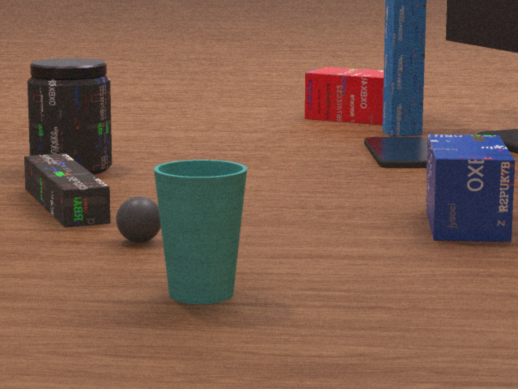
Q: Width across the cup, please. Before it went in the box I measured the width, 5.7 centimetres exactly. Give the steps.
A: Real size = 5.7 cm (from the question)
There's nothing to calculate: the width is 5.7 cm.
